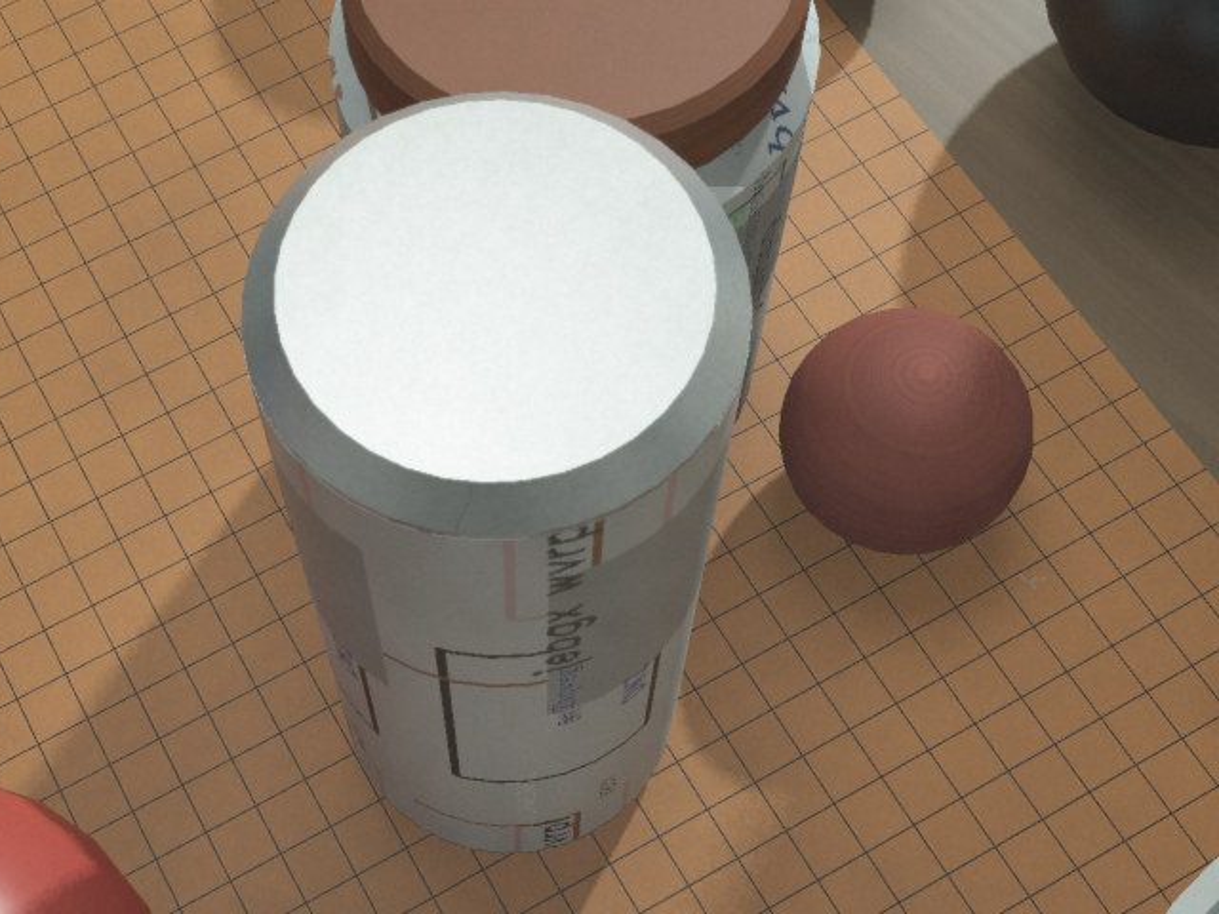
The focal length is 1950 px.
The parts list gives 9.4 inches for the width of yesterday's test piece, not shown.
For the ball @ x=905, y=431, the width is 1.5 inches.
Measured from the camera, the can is 7.5 inches away.
